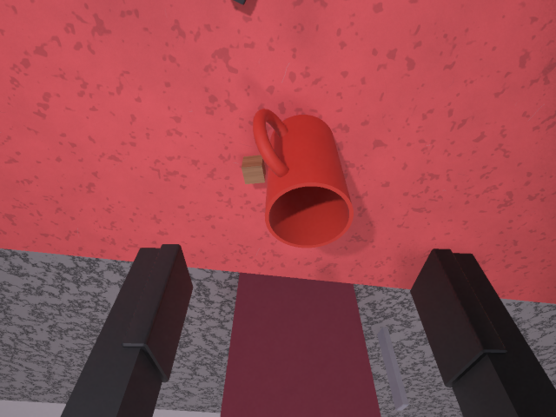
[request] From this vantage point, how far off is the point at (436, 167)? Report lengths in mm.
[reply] 321 mm.
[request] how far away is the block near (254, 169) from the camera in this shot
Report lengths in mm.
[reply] 301 mm.
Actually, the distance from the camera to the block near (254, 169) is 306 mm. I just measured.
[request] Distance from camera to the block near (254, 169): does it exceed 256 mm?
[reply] Yep.
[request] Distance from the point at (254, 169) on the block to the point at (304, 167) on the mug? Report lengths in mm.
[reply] 98 mm.
